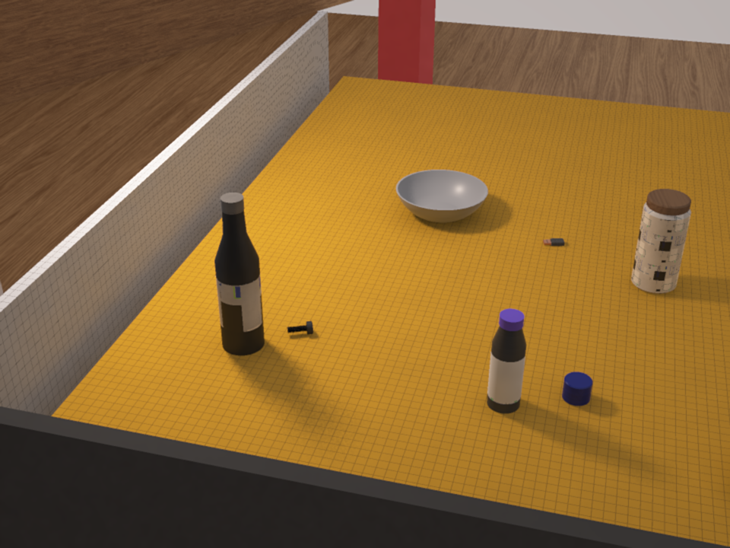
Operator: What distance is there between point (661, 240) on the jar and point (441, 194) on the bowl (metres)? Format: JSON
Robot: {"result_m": 0.45}
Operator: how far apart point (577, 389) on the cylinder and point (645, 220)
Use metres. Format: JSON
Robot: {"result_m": 0.34}
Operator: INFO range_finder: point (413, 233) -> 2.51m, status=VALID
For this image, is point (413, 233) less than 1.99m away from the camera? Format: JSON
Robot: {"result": false}
